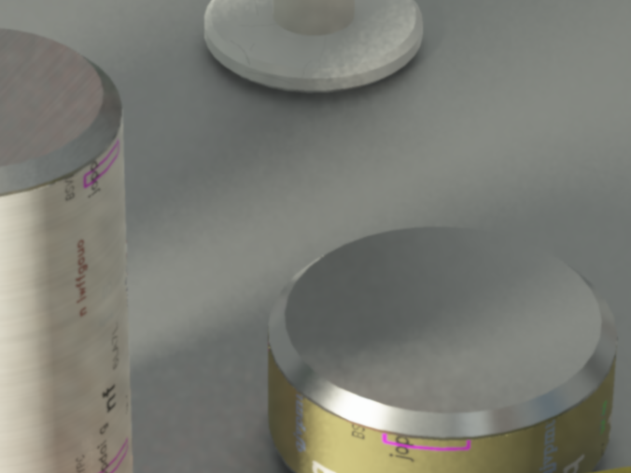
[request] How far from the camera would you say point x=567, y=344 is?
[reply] It's roughly 33.8 inches from the lens.
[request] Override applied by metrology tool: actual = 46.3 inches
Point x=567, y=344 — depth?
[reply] Depth: 46.3 inches.
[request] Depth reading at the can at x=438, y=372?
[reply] That's 45.8 inches.
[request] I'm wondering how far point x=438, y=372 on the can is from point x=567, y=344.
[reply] Straight line: 1.8 inches.
